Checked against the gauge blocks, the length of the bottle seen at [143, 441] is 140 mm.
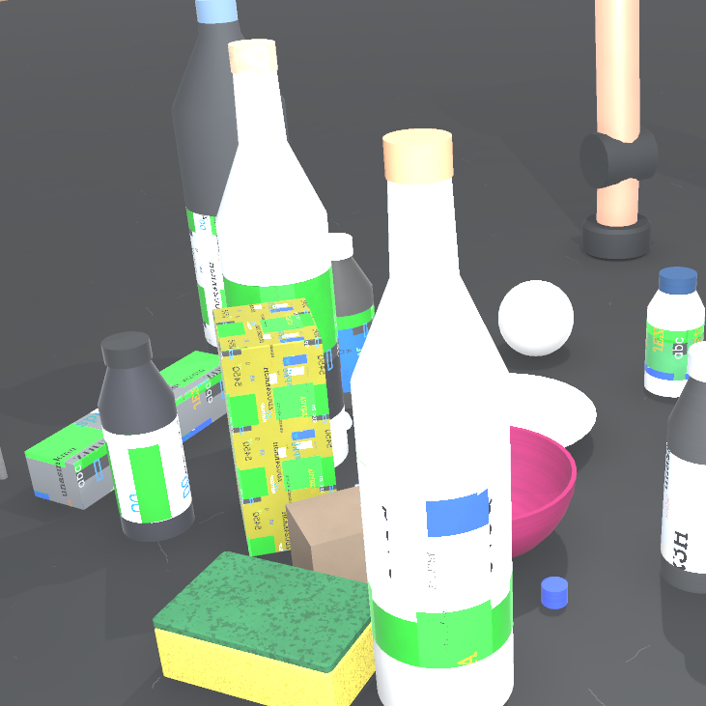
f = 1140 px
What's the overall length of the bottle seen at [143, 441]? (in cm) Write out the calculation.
True size = 14.0 cm, as given
There's nothing to calculate: the length is 14.0 cm.
